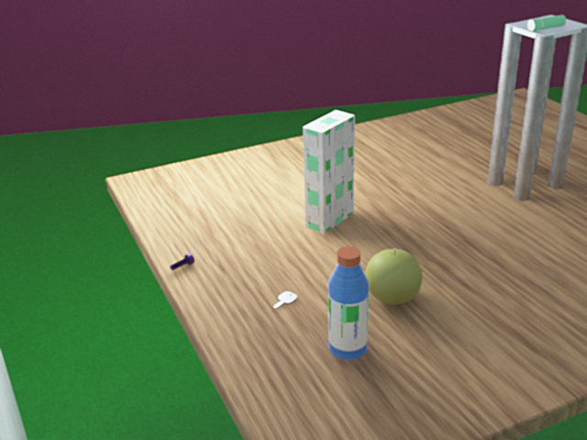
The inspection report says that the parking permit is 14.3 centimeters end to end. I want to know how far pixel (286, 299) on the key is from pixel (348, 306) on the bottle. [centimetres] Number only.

18.1

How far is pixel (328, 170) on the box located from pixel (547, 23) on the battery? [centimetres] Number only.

44.1

